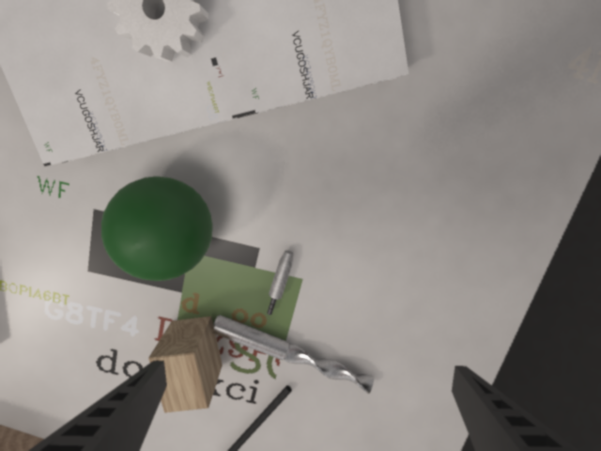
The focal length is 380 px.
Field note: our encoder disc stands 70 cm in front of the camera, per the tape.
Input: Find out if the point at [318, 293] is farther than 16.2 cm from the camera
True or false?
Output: true
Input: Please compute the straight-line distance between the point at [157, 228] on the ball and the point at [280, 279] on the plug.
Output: 8.6 cm
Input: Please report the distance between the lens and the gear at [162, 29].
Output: 17.4 cm
